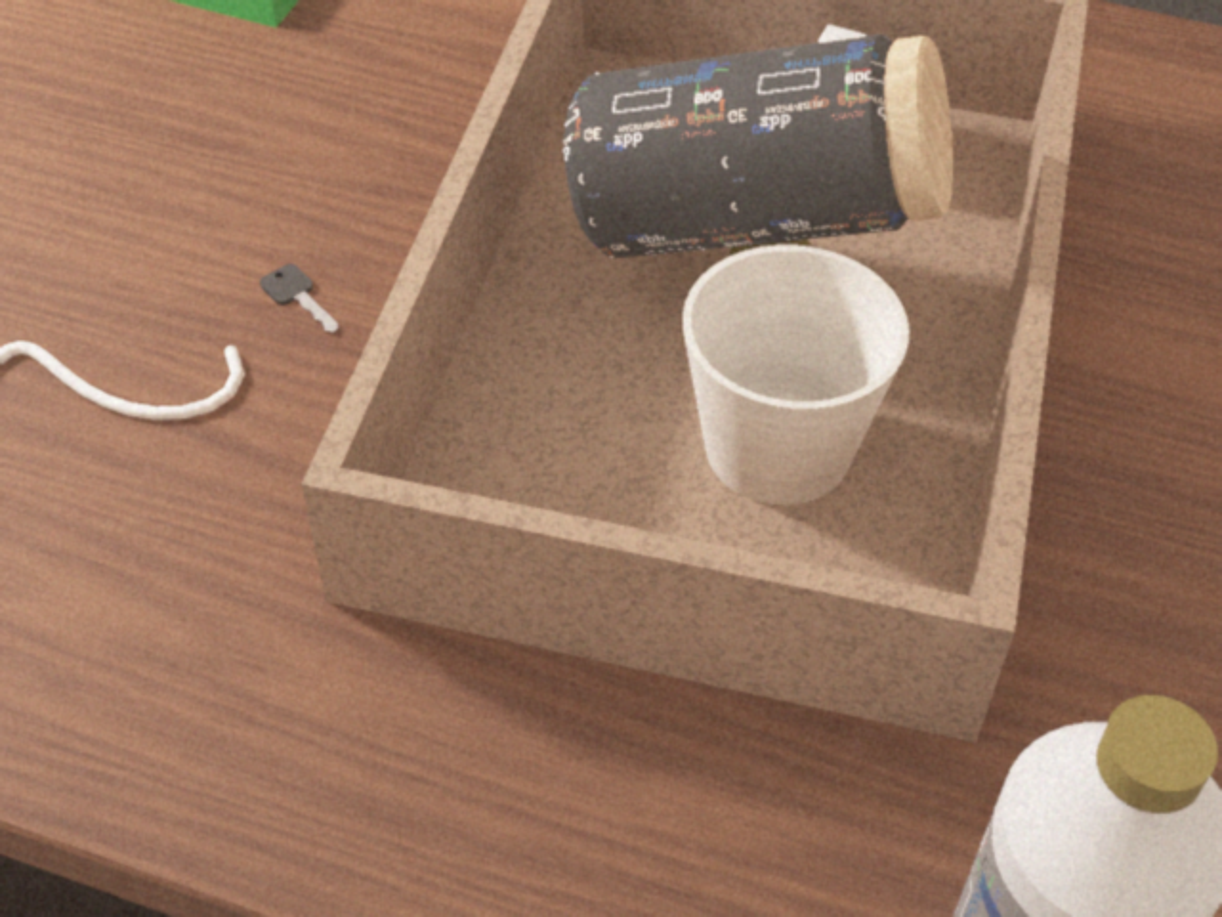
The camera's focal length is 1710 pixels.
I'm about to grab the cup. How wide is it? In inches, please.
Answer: 3.3
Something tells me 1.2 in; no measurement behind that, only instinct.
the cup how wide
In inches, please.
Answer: 3.3
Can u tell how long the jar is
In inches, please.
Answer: 6.4
